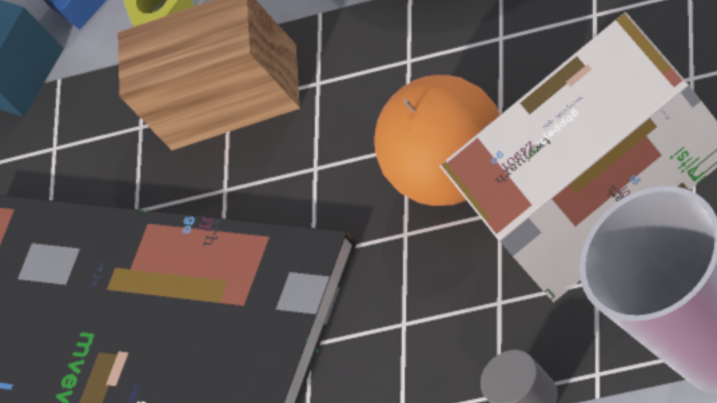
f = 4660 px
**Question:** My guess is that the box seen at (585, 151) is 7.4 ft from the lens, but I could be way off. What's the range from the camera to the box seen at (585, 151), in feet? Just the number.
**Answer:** 7.5

